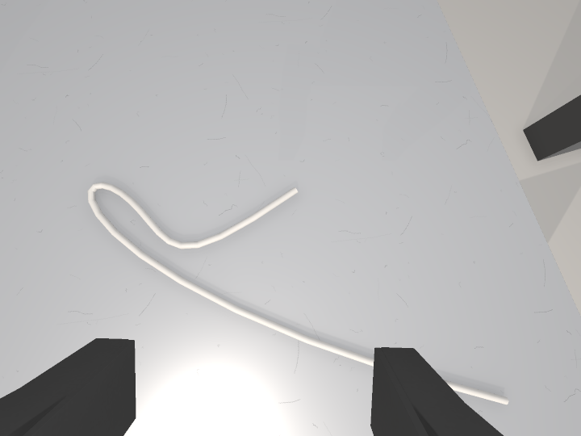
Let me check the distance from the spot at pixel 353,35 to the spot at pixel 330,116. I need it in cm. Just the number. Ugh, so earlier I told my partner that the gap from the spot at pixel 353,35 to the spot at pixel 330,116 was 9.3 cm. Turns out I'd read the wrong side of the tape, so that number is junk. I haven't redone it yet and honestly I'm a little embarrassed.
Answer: 10.6
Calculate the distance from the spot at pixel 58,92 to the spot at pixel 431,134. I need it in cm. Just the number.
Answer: 39.4
